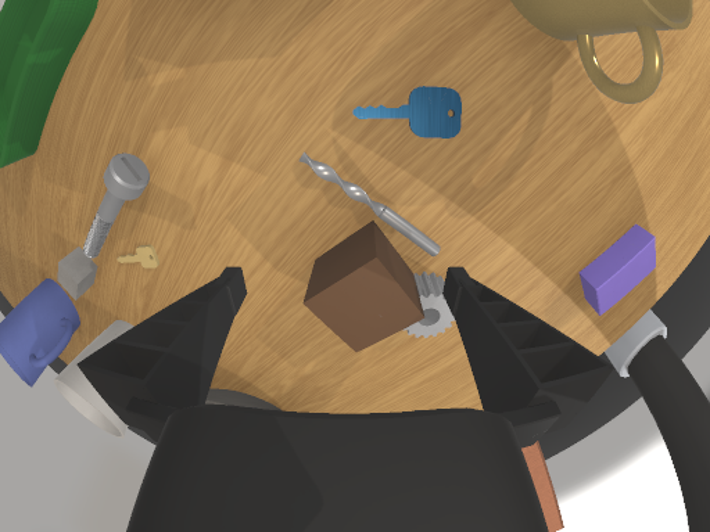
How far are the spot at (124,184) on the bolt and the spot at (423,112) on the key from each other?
169 mm

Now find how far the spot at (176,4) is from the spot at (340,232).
178 mm

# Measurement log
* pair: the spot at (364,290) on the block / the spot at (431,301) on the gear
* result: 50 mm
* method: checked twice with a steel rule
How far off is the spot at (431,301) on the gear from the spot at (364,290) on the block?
50 mm

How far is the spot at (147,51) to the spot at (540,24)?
225 mm

